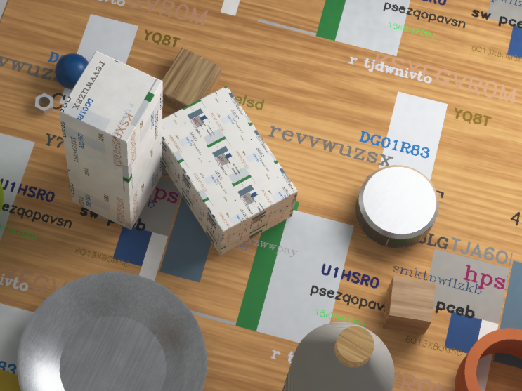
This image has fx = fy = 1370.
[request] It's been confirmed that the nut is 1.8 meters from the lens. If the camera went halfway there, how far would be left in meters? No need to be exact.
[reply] That would be 0.9 meters.
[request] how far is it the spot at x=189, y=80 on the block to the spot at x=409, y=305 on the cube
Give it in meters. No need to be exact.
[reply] 0.4 meters
